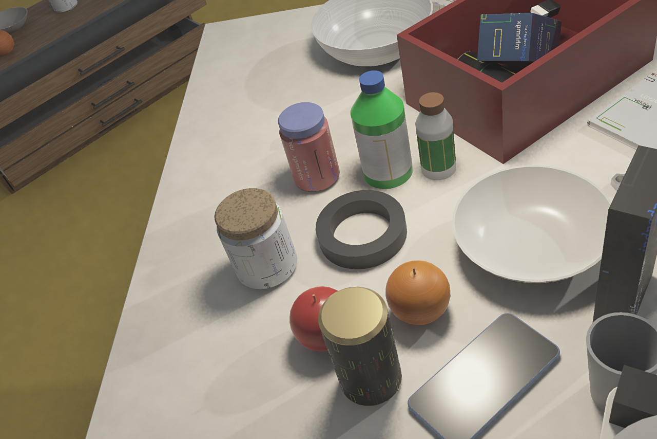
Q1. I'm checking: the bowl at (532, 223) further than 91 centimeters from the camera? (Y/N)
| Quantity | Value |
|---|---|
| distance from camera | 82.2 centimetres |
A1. N

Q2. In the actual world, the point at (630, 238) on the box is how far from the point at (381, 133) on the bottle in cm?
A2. Straight line: 34.1 centimeters.

